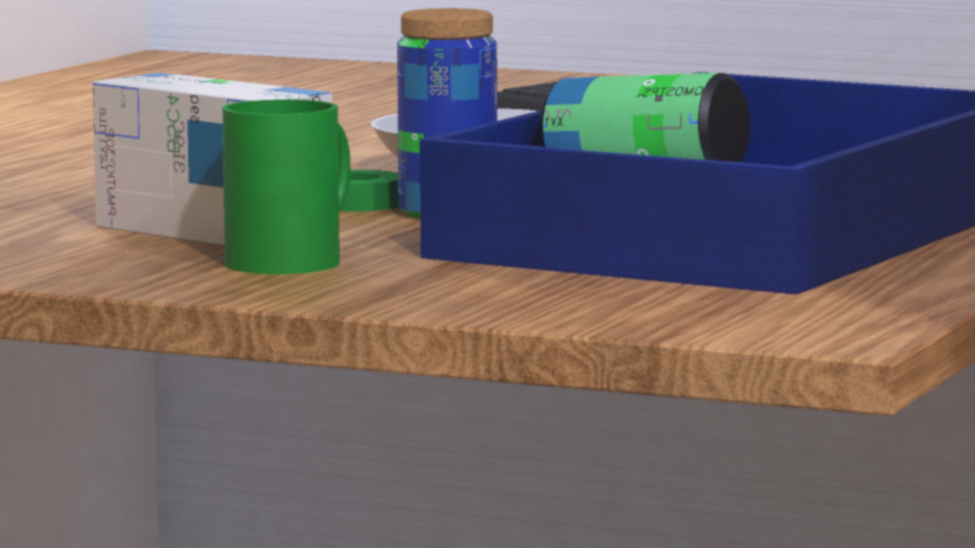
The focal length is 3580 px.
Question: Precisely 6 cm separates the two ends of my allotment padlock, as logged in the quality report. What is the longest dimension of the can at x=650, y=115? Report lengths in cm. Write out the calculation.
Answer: Distance from the camera: about 228.9 cm
Opposite edges: (543, 103), (750, 119)
Apparent span = sqrt((750 - 543)^2 + (119 - 103)^2) = 208 px
True span = distance from the camera * apparent span / focal length = 228.9 * 208 / 3580 = 13.3 cm
